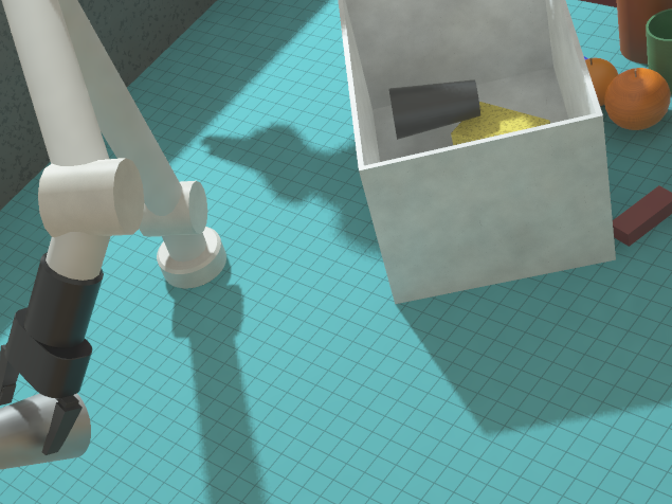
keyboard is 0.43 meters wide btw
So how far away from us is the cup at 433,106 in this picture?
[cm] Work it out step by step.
True span ≈ 5.7 cm
Edges: (432, 83), (439, 127)
Span in the image = √((439 − 432)² + (127 − 83)²) = 45 px
Focal length ≈ 1330 px
Depth = focal length × true span ÷ span in the image = 1330 × 5.7 ÷ 45 = 168.5 cm
